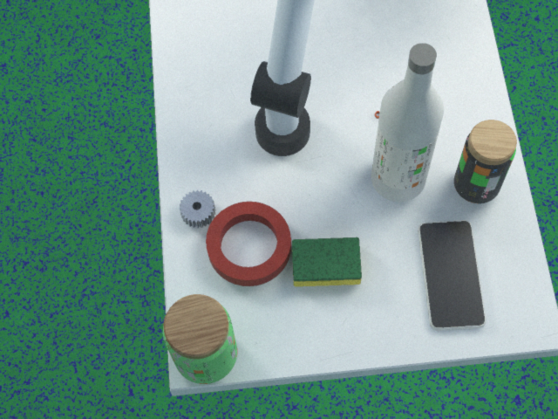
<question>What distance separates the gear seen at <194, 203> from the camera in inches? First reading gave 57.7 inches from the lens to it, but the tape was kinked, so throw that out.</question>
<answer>It's 50.8 inches away.</answer>
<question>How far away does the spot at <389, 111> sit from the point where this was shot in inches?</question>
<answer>44.6 inches, roughly.</answer>
